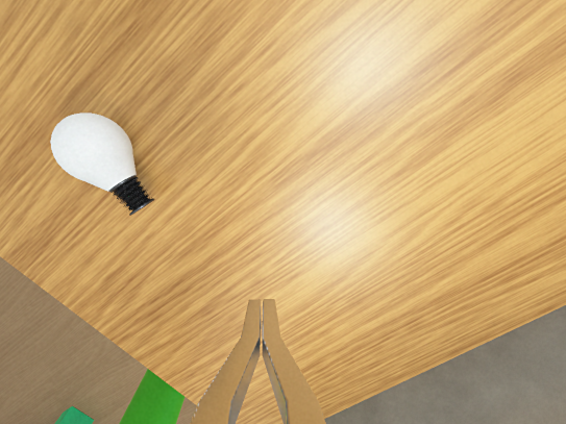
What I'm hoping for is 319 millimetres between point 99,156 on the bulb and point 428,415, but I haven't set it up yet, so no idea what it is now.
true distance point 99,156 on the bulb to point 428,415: 517 millimetres
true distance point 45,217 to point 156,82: 181 millimetres
